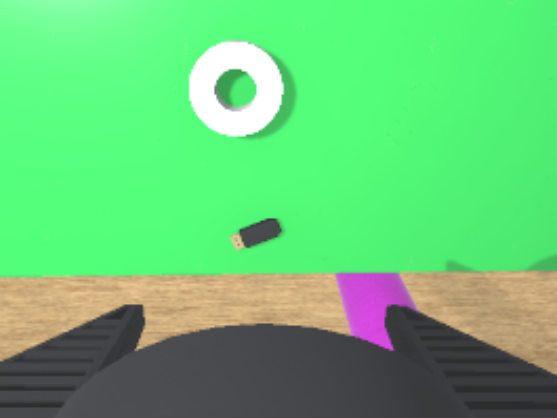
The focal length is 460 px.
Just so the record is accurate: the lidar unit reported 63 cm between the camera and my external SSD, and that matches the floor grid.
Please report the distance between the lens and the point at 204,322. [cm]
150.1
